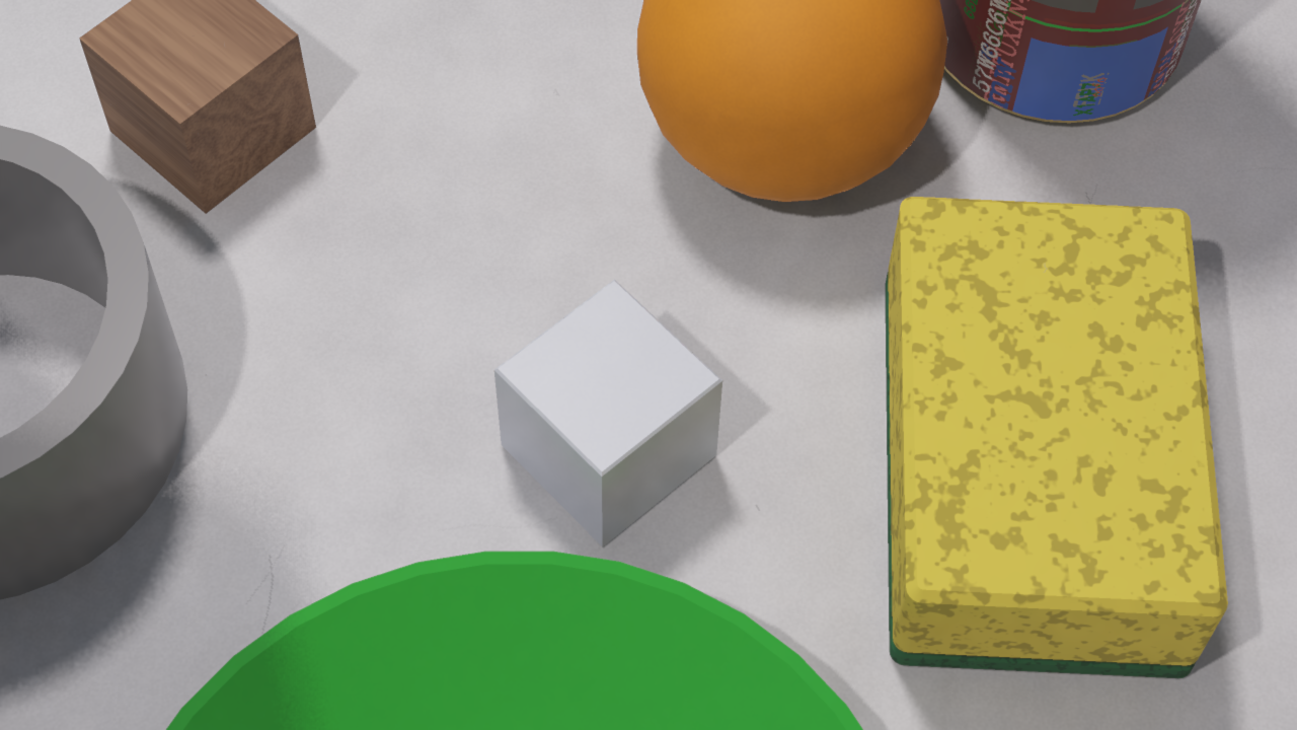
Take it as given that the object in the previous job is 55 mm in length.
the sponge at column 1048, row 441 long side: 103 mm
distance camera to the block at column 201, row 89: 494 mm
